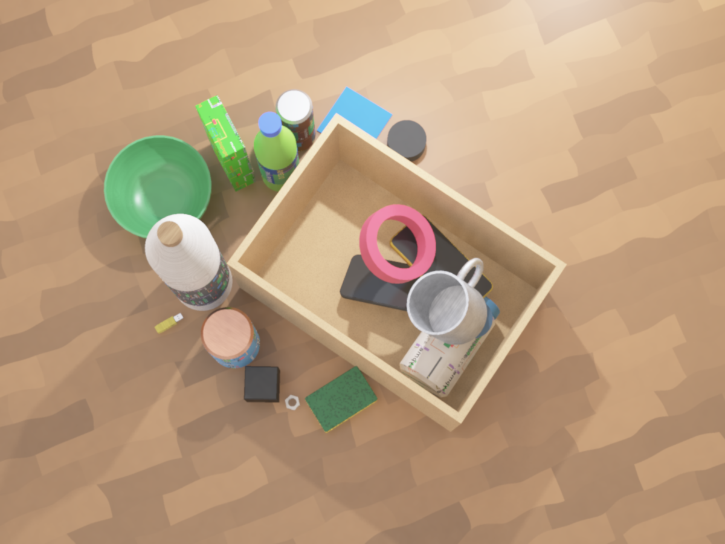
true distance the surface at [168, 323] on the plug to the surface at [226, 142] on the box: 1 foot
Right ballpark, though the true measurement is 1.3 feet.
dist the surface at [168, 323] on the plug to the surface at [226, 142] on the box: 1.3 feet
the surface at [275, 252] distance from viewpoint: 7.5 feet
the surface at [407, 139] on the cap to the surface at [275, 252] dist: 1.2 feet
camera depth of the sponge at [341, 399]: 7.2 feet
